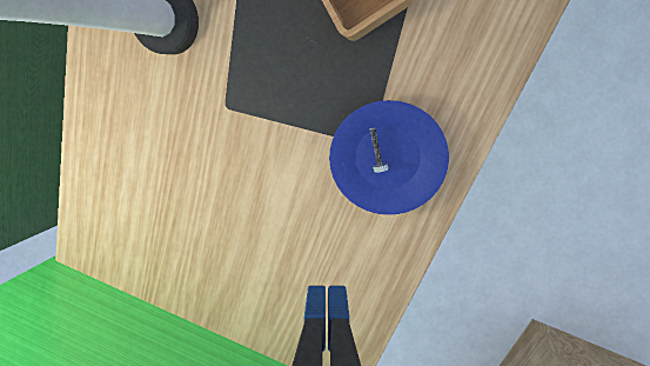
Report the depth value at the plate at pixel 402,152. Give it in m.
0.43
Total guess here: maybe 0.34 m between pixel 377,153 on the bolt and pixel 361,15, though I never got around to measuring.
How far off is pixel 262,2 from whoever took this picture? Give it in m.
0.41
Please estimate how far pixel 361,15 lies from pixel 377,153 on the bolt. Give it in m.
0.17
